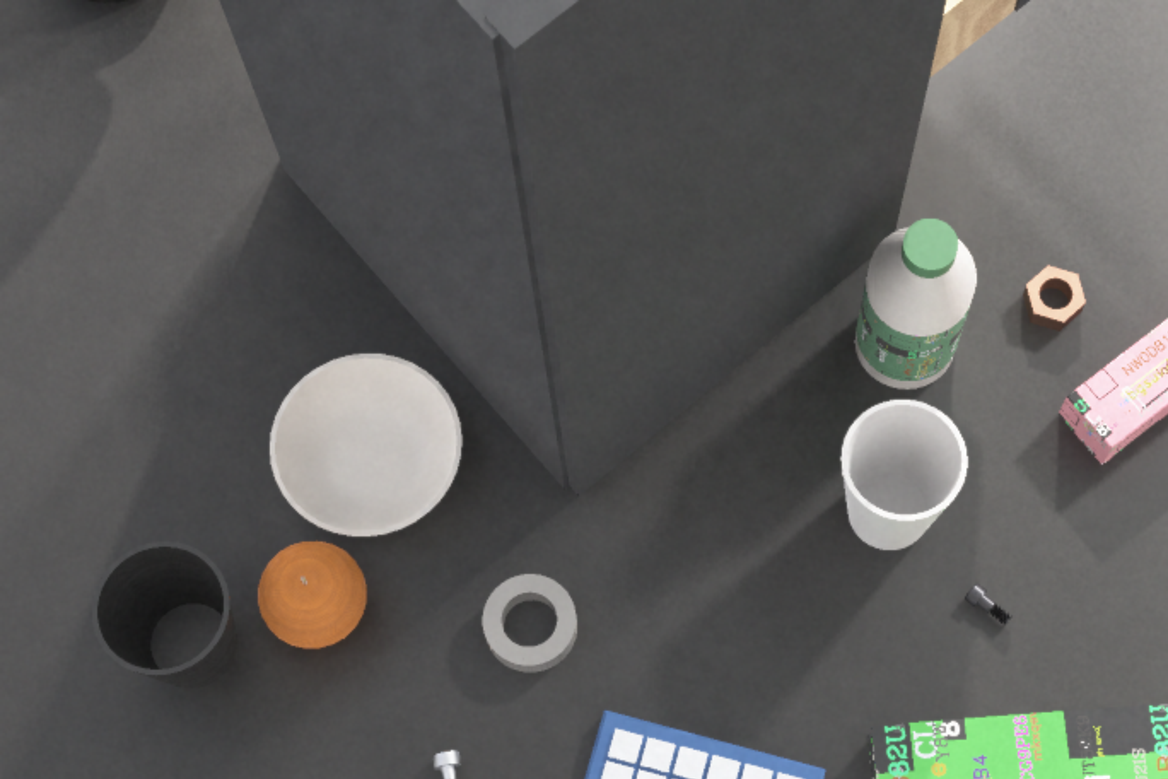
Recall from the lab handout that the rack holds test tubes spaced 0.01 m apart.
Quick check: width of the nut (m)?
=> 0.04 m
